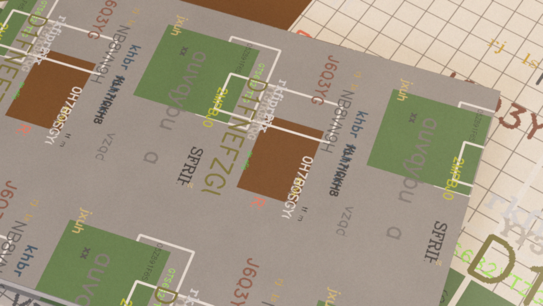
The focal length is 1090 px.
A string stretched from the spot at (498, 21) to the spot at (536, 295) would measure 13.3 centimeters.
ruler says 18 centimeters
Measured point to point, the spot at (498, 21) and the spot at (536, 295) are 18 centimeters apart.
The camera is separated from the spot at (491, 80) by 63.4 centimeters.
